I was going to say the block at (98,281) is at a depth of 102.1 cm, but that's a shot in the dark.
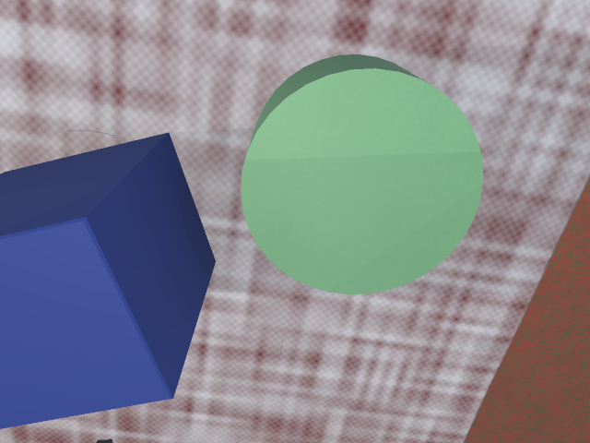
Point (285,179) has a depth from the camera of 10.2 cm.
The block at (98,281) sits 8.1 cm from the camera.
